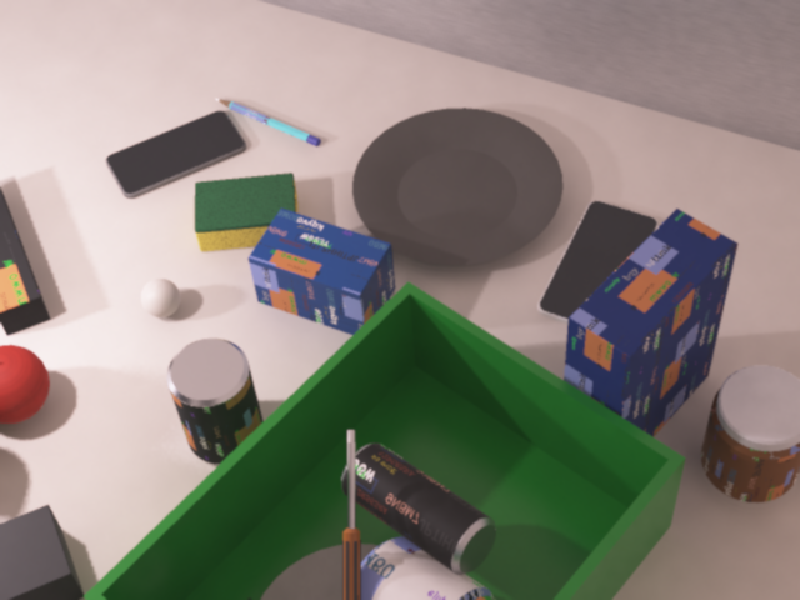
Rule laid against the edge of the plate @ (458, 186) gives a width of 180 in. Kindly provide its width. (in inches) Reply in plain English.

That 180 in doesn't fit this picture. I'd estimate 8.8 in.

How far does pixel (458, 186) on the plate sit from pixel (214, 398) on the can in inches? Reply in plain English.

The distance is about 16.2 in.

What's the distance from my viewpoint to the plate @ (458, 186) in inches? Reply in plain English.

58.2 in.

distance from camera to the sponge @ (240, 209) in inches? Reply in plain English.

Depth: 56.3 in.

